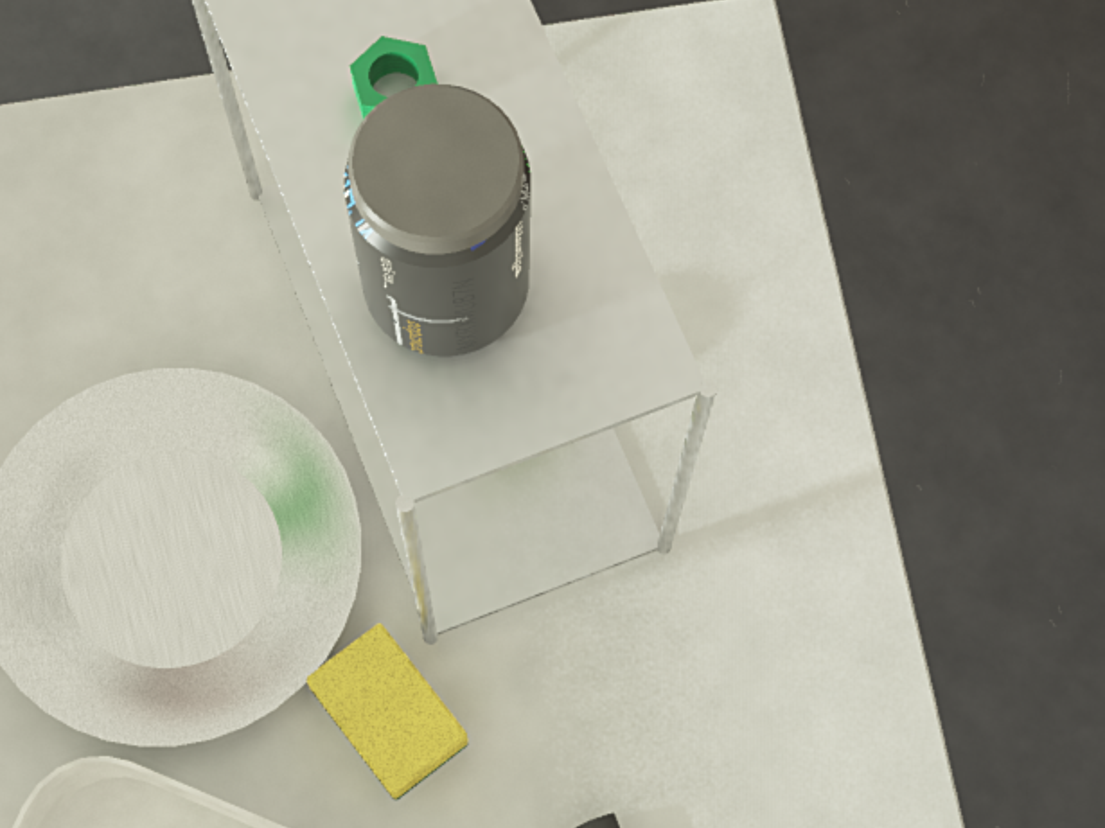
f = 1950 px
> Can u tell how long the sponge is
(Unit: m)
The longest visible dimension of the sponge is 0.089 m.
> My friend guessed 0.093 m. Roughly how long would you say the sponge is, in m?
The longest visible dimension of the sponge is 0.089 m.
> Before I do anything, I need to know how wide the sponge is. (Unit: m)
The true width of the sponge is 0.056 m.
